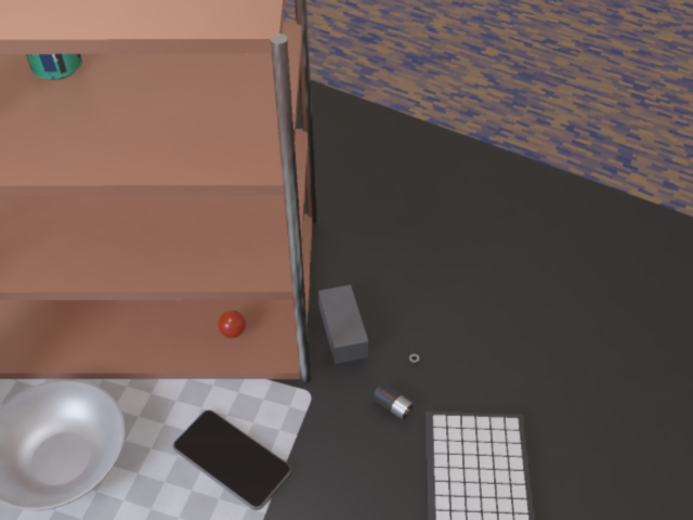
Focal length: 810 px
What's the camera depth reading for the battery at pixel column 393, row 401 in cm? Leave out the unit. 108.1
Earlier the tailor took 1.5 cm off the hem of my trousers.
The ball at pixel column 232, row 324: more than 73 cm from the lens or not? yes
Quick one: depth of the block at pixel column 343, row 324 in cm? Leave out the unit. 114.9
